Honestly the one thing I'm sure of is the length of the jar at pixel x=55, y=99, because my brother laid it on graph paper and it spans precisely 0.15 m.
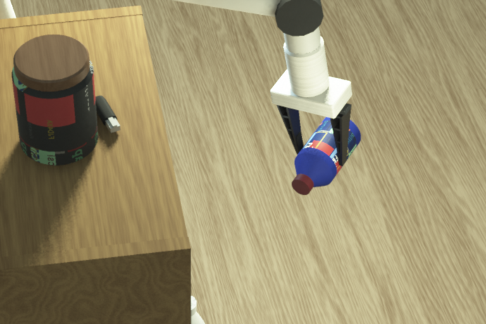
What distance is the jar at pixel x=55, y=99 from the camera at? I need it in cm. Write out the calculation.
True size = 15.0 cm (from the question)
Endpoints: (49, 34), (59, 165)
Apparent size = √((59 − 49)² + (165 − 34)²) = 131 px
Focal length ≈ 1430 px
Distance from the camera = focal length × true size / apparent size = 1430 × 15.0 / 131 = 163.7 cm
